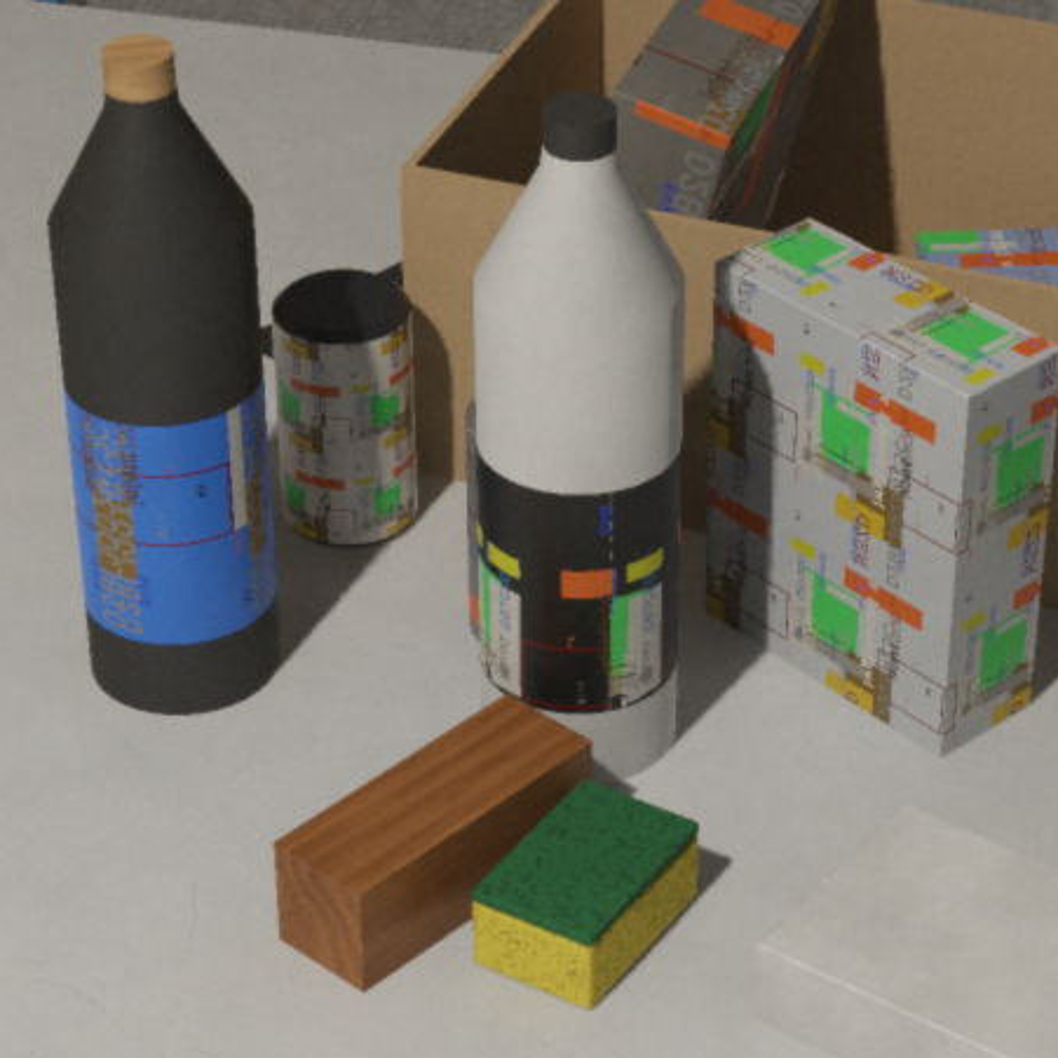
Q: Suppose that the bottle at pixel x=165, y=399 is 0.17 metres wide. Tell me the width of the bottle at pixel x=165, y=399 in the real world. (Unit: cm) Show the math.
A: Real size ≈ 17.0 cm (from the question)
No estimate is needed, so the answer is 17.0 cm.
